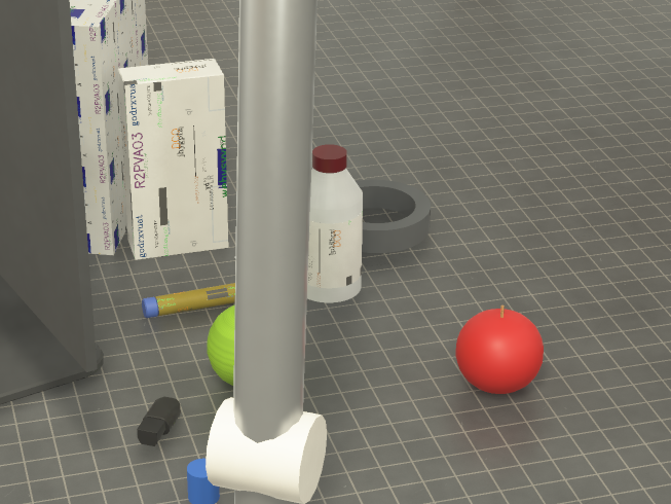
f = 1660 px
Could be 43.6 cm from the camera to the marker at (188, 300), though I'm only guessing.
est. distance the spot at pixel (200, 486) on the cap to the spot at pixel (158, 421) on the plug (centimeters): 9.6
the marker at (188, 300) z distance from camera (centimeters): 144.9
